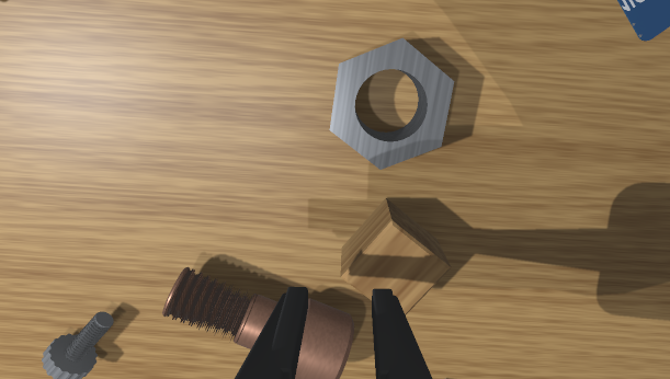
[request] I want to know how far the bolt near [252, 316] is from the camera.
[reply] Its depth is about 6.7 inches.
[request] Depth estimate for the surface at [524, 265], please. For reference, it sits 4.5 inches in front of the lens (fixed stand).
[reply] That's given as 4.5 inches.
